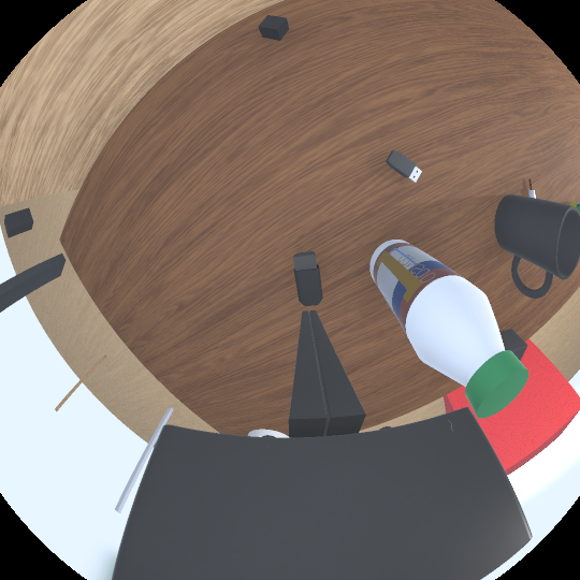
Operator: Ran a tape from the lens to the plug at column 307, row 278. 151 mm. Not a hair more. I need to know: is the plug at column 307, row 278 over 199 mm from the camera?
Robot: Nope.
